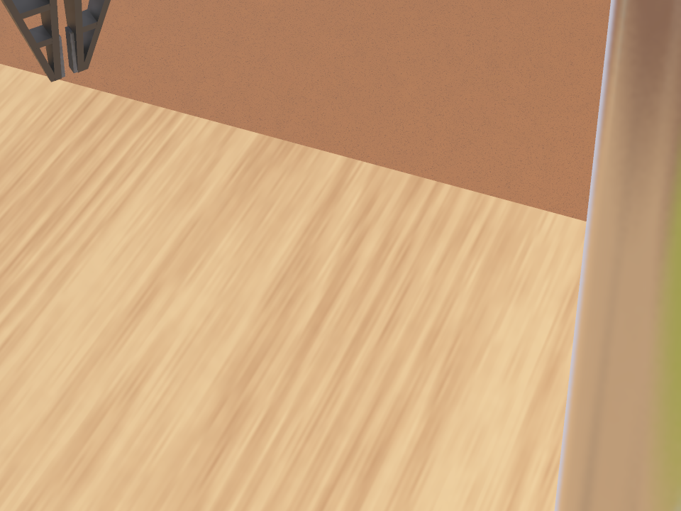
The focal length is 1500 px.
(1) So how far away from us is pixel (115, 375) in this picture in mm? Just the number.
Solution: 804
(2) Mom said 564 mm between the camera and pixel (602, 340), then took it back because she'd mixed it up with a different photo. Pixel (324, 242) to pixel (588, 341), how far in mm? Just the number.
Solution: 673
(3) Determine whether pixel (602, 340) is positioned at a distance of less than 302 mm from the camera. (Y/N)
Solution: Y
